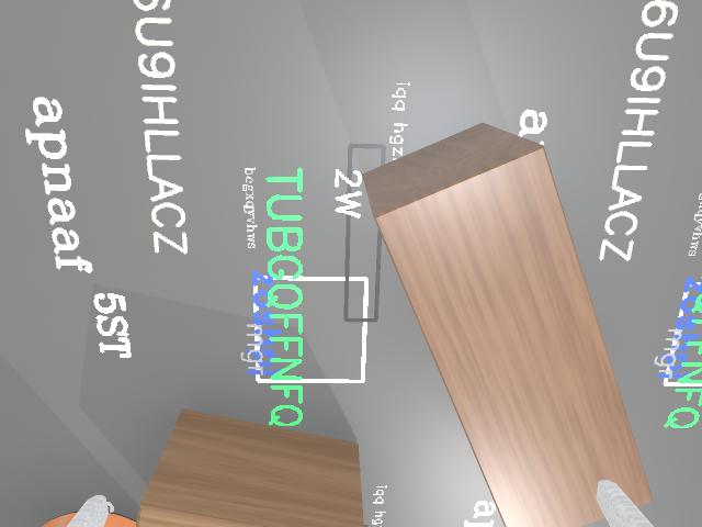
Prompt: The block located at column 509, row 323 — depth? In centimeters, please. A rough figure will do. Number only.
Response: 18

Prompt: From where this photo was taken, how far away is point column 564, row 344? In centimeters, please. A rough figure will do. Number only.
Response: 18

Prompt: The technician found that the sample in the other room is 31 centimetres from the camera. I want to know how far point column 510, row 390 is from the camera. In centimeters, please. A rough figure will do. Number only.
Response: 18

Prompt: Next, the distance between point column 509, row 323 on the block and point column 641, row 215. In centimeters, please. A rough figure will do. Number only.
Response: 10

